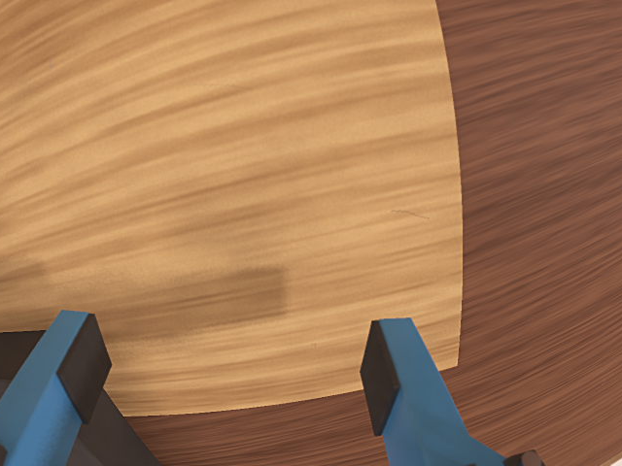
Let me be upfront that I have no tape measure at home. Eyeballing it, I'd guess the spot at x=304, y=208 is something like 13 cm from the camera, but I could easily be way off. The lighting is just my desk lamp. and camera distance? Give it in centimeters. The depth is 11.7 centimetres.
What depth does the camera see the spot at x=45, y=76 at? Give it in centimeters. Roughly 9 centimetres.
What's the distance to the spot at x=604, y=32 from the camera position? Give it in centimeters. 9.6 centimetres.
